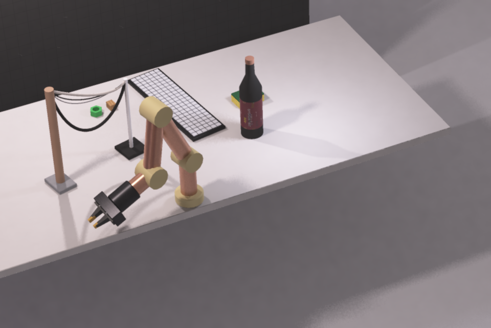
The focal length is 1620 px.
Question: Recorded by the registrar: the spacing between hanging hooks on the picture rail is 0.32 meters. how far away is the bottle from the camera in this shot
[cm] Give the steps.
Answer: Real size ~ 7.4 cm
Edge pixels: (239, 97), (261, 97)
Size in pixels = 261 - 239 = 22 px
Depth = focal length * real size / size in pixels = 1620 * 7.4 / 22 = 544.9 cm
